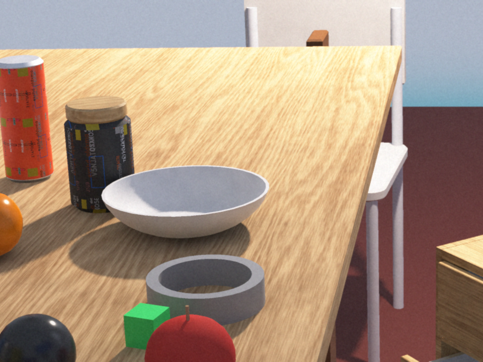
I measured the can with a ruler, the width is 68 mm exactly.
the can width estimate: 68 mm.
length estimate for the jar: 154 mm.
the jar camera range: 1557 mm.
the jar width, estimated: 85 mm.
